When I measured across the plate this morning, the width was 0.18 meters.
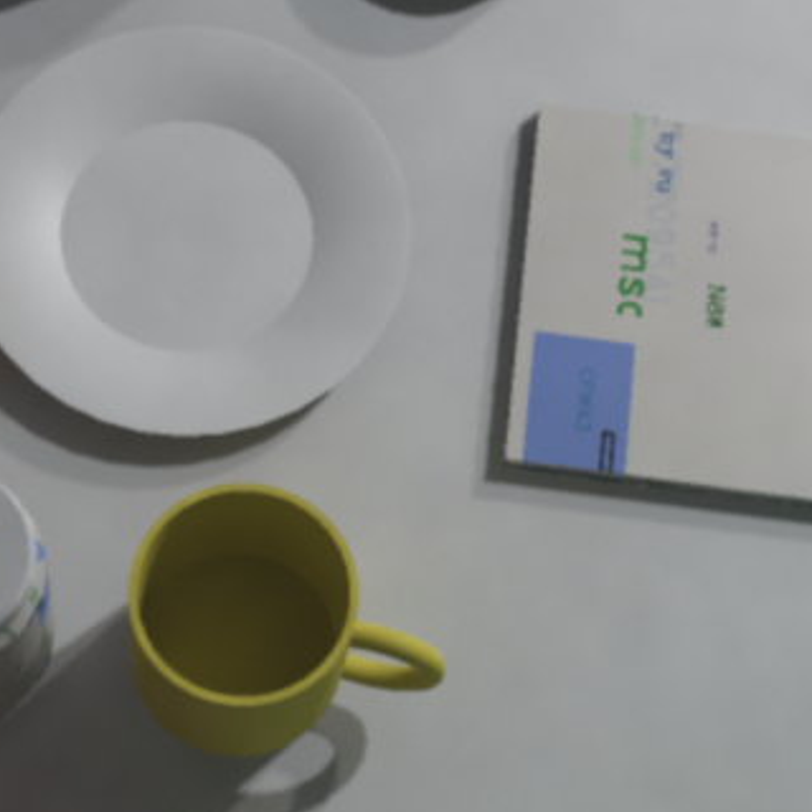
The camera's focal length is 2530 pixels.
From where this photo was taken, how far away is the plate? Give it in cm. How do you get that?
Physical span = 18.0 cm, as given
Endpoints: (35, 79), (336, 381)
Span in the image = √((336 − 35)² + (381 − 79)²) = 426 px
Distance from the camera = focal length × physical span / span in the image = 2530 × 18.0 / 426 = 106.9 cm
